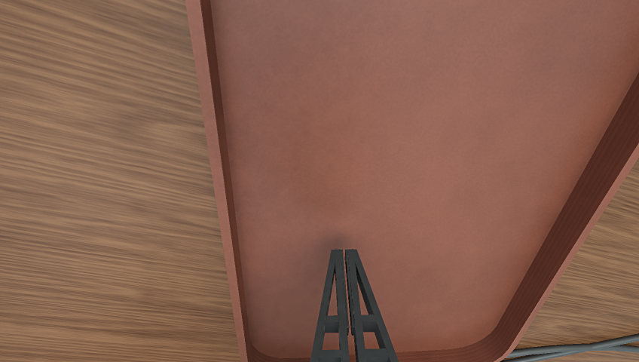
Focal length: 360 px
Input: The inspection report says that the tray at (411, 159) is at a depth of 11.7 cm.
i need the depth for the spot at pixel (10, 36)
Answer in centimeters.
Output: 8.9
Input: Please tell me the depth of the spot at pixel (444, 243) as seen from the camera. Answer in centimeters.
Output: 14.1
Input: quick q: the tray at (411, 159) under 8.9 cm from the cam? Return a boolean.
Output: false
